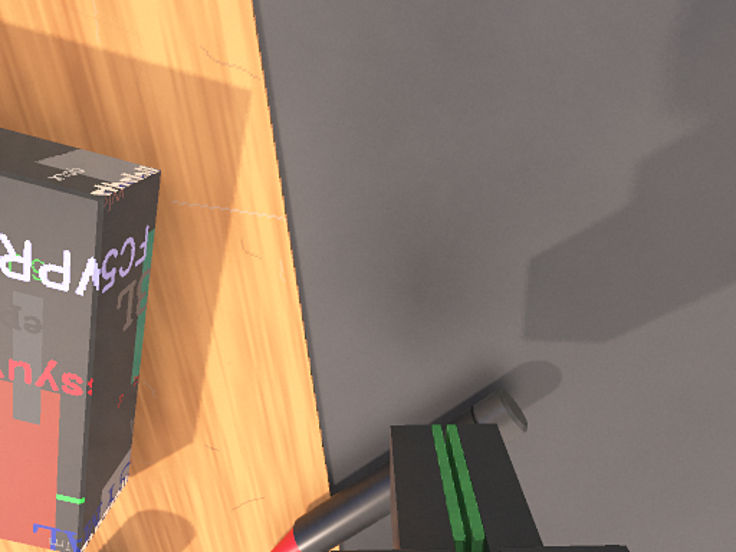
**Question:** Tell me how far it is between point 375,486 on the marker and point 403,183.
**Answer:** About 3.2 in, straight-line.

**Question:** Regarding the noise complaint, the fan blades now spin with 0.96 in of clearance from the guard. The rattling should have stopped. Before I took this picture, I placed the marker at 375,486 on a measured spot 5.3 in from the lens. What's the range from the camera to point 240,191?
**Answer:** Depth: 4.6 in.

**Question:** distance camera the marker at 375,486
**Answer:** 5.3 in from the camera.

